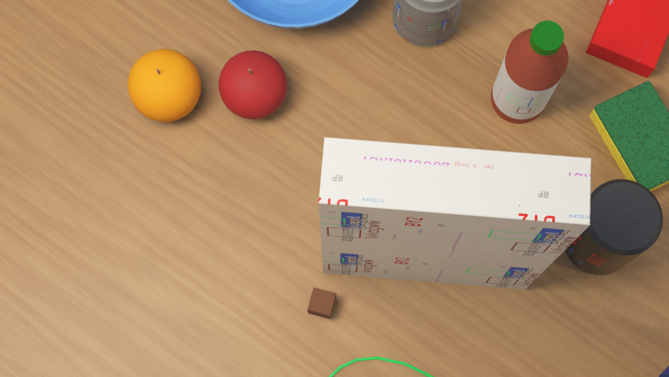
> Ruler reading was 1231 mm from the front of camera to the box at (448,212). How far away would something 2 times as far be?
2462 mm
